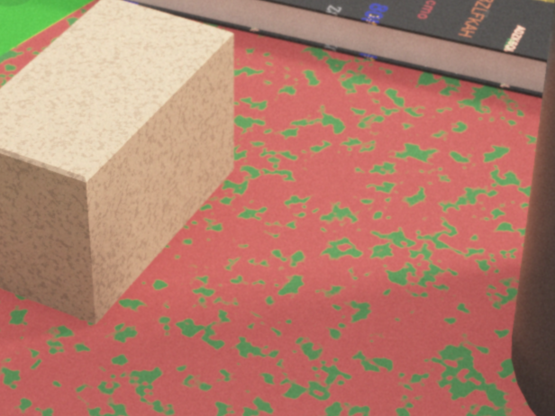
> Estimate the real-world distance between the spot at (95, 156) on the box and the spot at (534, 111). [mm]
141 millimeters
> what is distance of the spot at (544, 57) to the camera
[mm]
466 millimeters
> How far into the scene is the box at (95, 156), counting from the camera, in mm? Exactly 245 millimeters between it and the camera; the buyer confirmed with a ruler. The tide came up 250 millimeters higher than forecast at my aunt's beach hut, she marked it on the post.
245 millimeters
